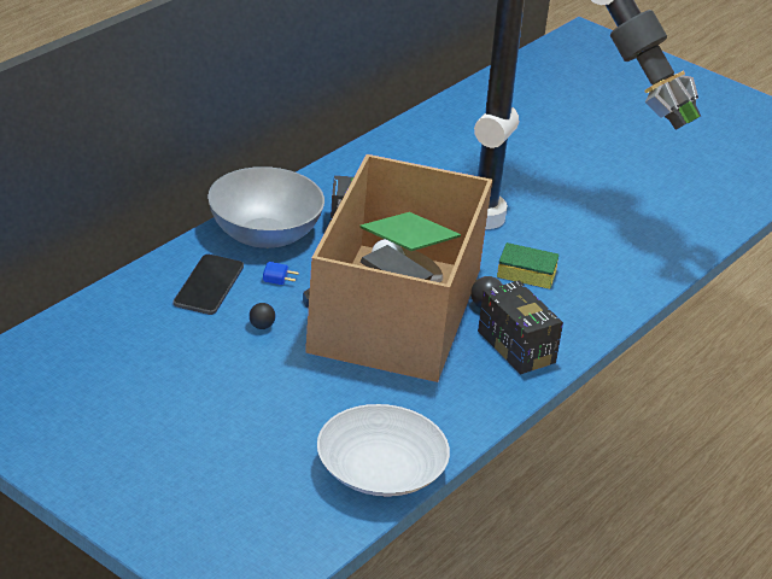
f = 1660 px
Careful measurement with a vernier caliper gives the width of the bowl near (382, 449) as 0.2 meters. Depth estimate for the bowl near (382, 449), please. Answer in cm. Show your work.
Actual size ≈ 20.0 cm (from the question)
Endpoints: (317, 449), (449, 449)
Size in the image = 449 - 317 = 132 px
Depth = focal length × actual size / size in the image = 1660 × 20.0 / 132 = 251.5 cm
